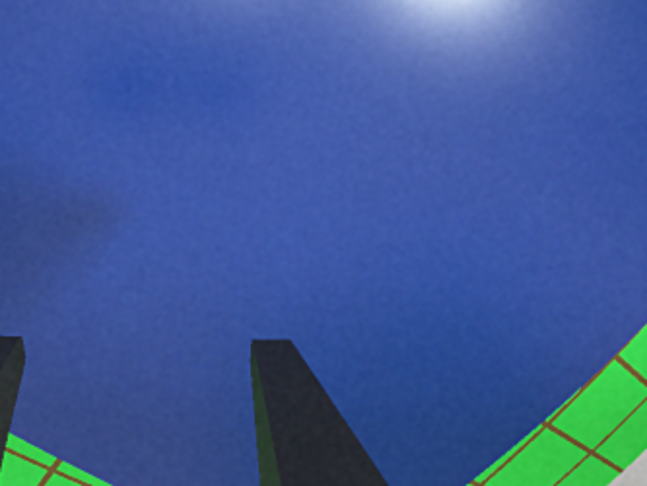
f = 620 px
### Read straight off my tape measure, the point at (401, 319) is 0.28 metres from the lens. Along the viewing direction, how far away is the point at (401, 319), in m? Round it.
0.28 metres

